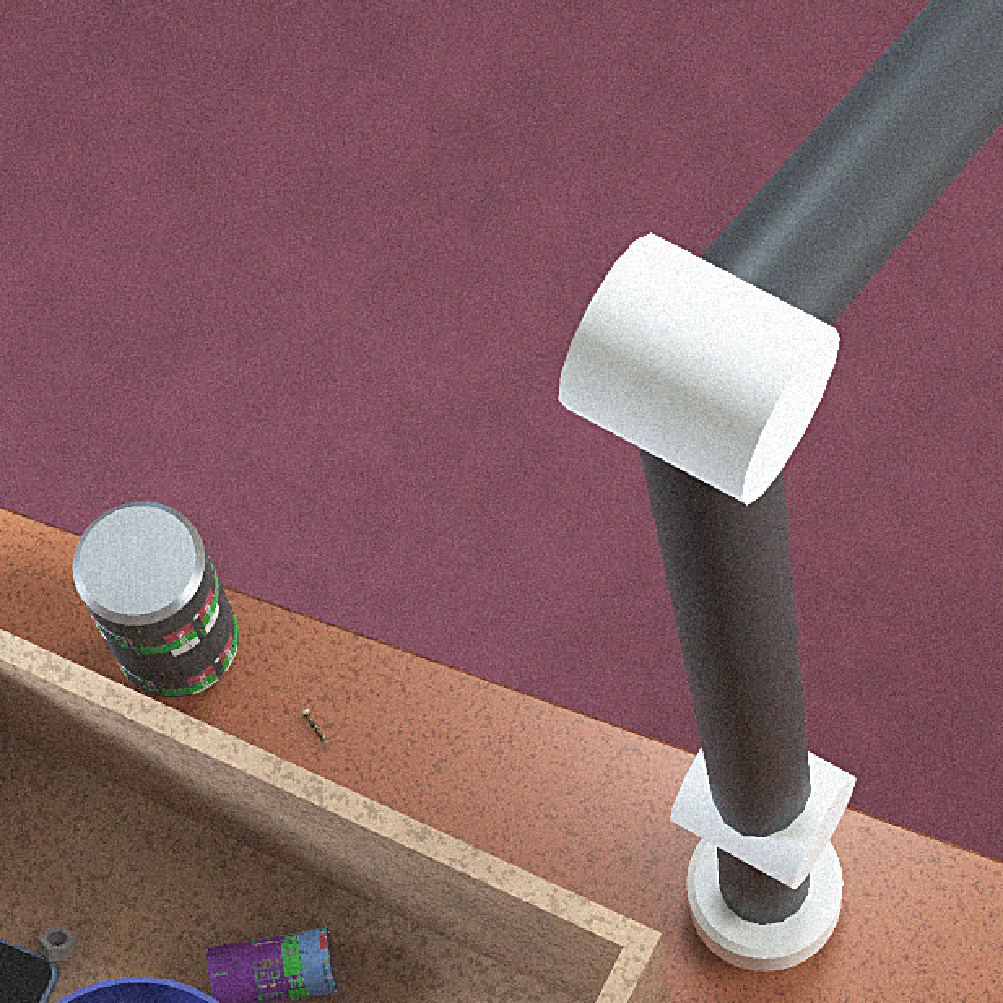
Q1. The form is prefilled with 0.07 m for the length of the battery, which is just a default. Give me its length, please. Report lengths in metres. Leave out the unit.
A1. 0.06

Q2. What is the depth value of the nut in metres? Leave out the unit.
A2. 1.75

